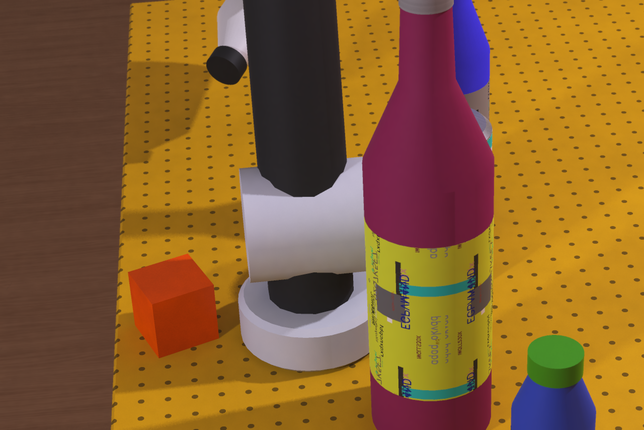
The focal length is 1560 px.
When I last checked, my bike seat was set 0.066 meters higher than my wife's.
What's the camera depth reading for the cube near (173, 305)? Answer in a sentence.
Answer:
The cube near (173, 305) has a depth from the camera of 1.045 meters.
